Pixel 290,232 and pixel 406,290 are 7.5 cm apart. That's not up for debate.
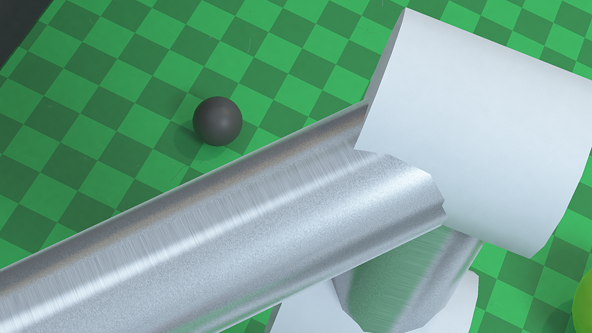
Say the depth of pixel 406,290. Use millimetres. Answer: about 462 millimetres
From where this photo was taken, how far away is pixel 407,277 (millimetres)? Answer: about 457 millimetres
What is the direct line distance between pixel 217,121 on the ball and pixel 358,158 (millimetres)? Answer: about 299 millimetres
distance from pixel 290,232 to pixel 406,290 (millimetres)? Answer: 75 millimetres
